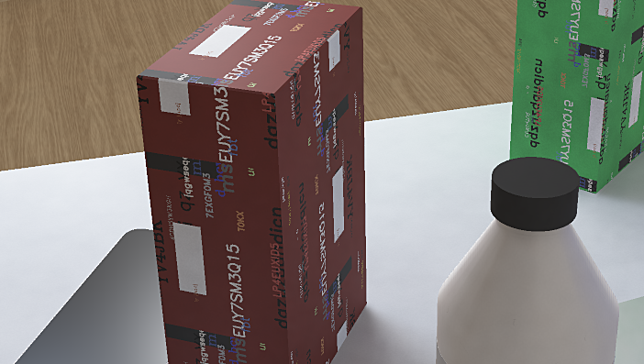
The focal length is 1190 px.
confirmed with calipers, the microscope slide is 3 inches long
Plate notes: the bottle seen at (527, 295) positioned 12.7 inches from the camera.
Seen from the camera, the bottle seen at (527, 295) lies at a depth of 12.7 inches.
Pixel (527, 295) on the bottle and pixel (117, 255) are 10.4 inches apart.
